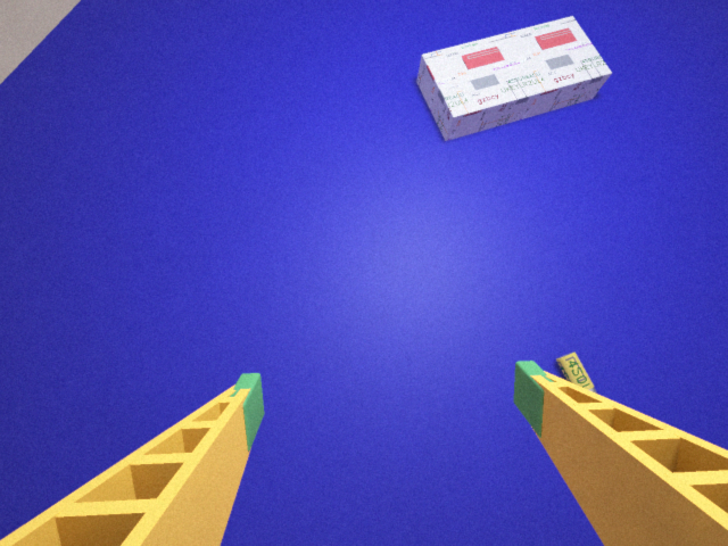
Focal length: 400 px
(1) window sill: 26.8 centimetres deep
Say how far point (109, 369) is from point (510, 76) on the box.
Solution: About 51.3 centimetres.
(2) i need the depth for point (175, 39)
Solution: About 51 centimetres.
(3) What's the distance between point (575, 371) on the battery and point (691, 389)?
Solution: About 12.1 centimetres.
